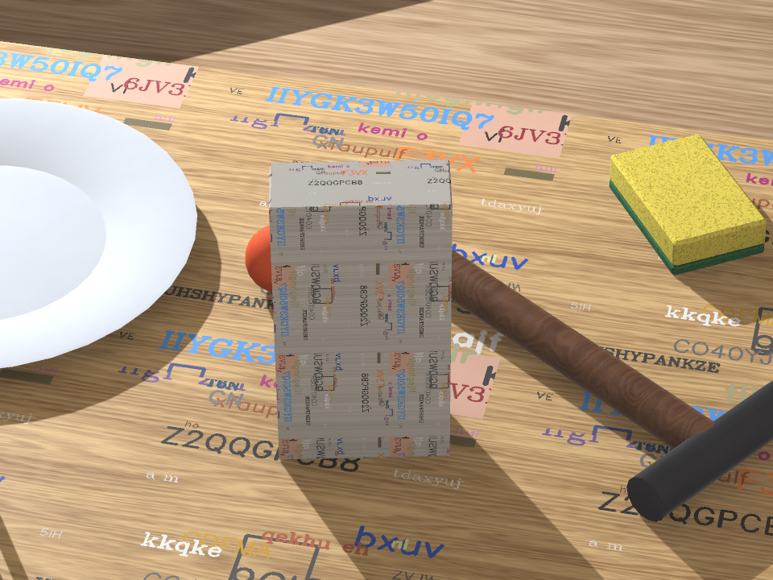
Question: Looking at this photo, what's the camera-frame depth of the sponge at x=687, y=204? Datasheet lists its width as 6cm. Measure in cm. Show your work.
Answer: True size ≈ 6.0 cm (given)
Edges: (644, 234), (730, 173)
Size in the image = sqrt((730 - 644)^2 + (234 - 173)^2) = 105 px
Focal length ≈ 2890 px
Depth = focal length * true size / size in the image = 2890 * 6.0 / 105 = 165.1 cm
